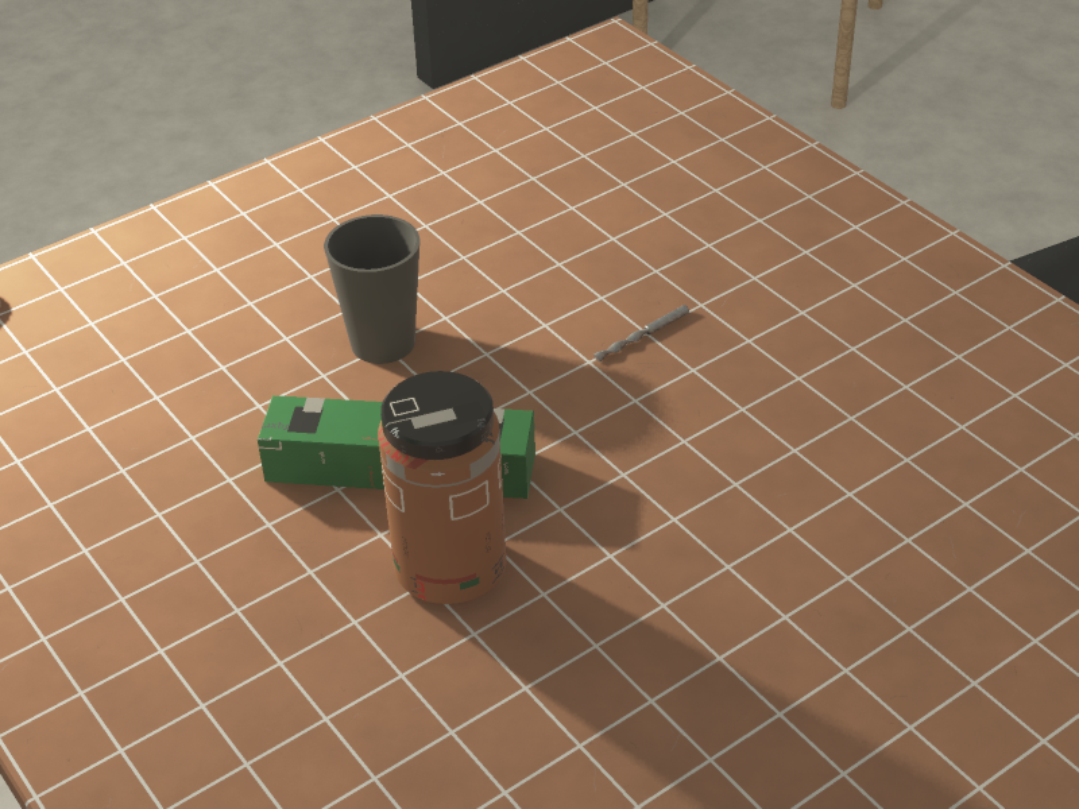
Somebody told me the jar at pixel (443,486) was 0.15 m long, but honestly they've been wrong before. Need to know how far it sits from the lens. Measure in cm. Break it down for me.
Real size ≈ 15.7 cm
Edge pixels: (433, 371), (454, 603)
Size in pixels = sqrt((454 - 433)^2 + (603 - 371)^2) = 233 px
Focal length ≈ 1730 px
Distance = focal length * real size / size in pixels = 1730 * 15.7 / 233 = 116.6 cm
